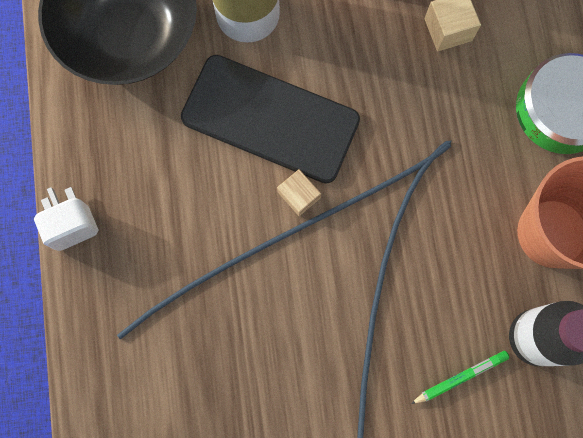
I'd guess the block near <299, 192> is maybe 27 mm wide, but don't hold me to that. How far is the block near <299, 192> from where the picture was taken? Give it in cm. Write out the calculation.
True size ≈ 3.1 cm
Endpoints: (287, 179), (311, 206)
Apparent size = sqrt((311 - 287)^2 + (206 - 179)^2) = 36 px
Focal length ≈ 740 px
Depth = focal length * true size / apparent size = 740 * 3.1 / 36 = 63.7 cm
